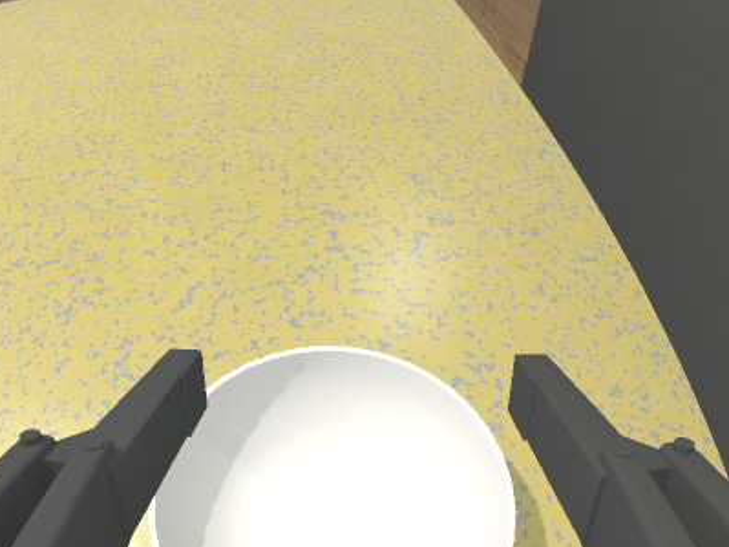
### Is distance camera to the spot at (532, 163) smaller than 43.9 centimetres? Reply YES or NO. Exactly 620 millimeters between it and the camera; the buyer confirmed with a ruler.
NO

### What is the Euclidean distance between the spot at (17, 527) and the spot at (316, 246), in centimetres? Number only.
40.4

